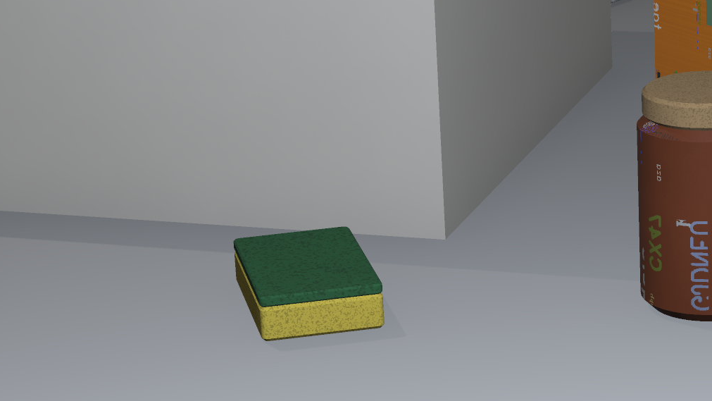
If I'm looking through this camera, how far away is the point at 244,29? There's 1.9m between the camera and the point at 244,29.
1.9m
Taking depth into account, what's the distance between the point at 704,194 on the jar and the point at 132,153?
0.5m
